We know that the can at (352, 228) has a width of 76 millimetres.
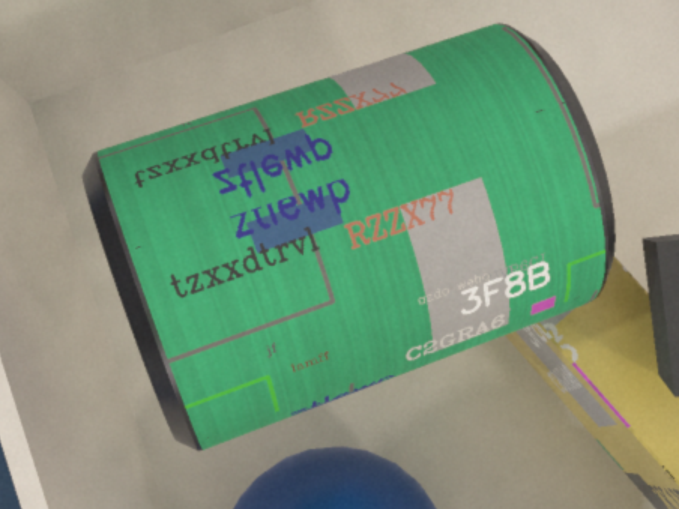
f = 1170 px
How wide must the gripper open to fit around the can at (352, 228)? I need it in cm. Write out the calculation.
True size ≈ 7.6 cm (as stated)
Answer: 7.6 cm
